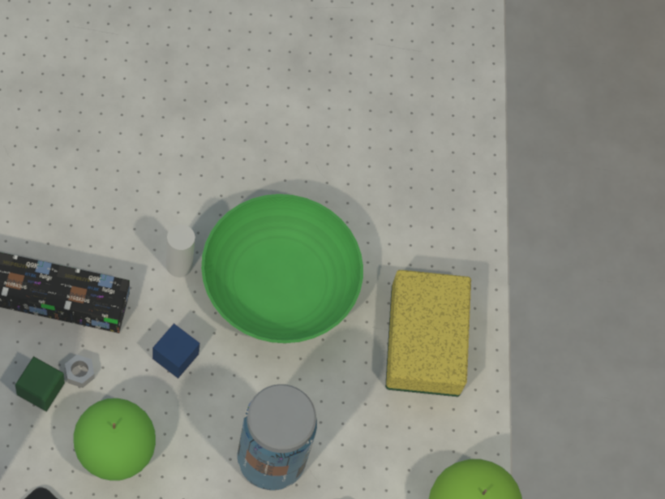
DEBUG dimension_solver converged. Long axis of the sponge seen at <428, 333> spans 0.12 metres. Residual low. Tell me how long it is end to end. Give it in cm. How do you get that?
Actual span ≈ 12.0 cm, as given
No estimate is needed, so the answer is 12.0 cm.
